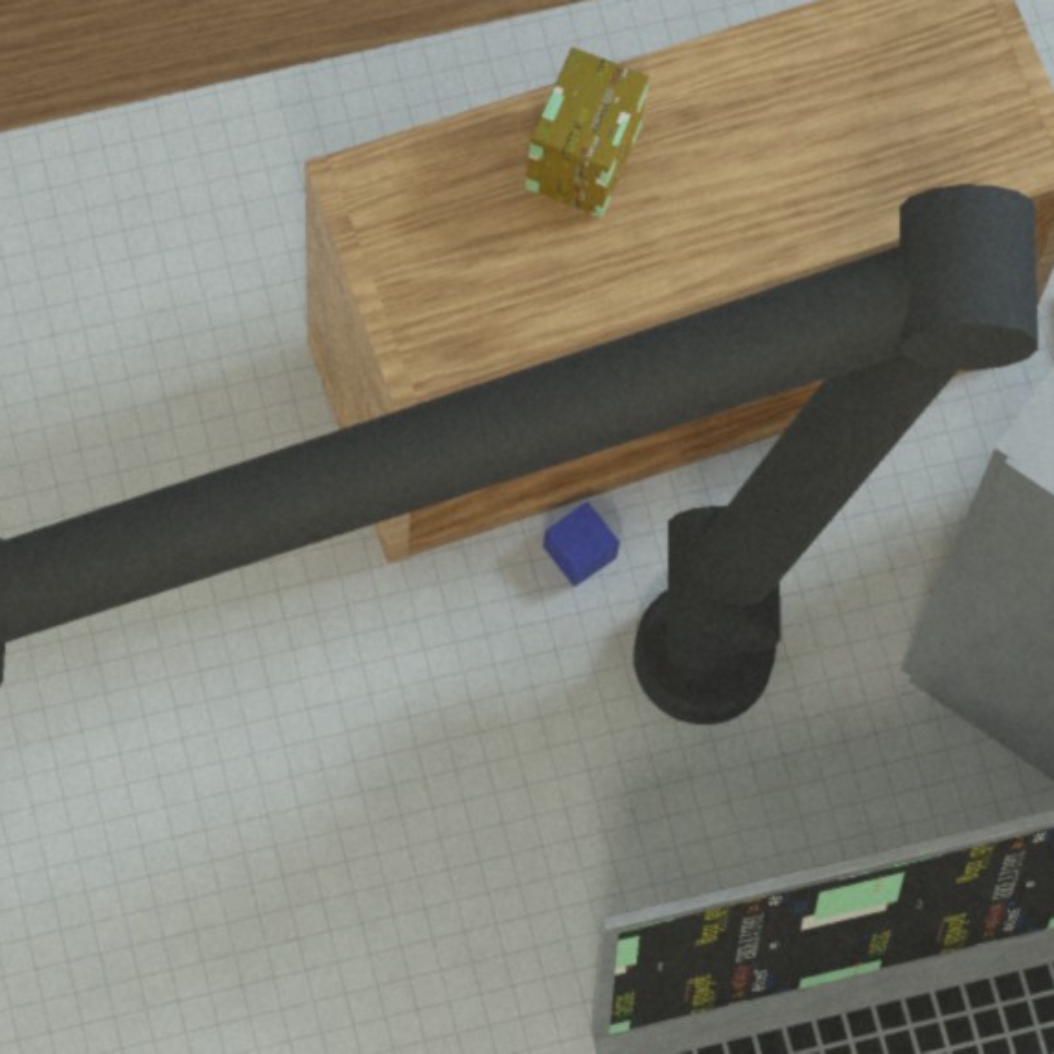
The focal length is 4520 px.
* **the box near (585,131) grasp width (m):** 0.05
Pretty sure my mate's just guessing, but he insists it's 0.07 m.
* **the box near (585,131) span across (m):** 0.05
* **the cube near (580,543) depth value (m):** 2.86
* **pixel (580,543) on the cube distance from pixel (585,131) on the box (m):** 0.38
